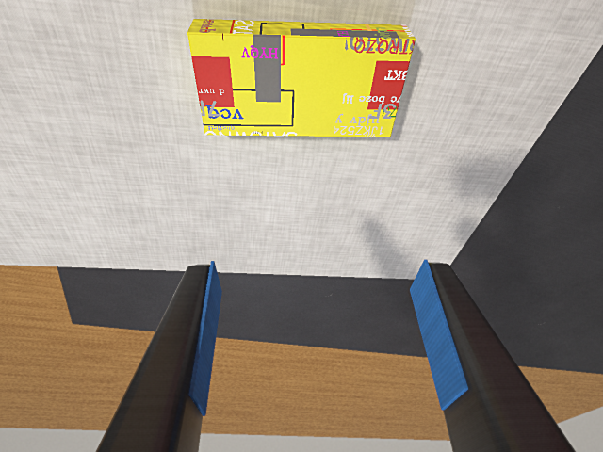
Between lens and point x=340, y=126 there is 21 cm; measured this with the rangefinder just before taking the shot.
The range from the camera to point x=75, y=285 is 34 cm.
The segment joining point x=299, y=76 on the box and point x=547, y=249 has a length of 30 cm.
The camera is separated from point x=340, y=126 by 21 cm.
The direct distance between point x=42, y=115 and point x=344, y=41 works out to 18 cm.
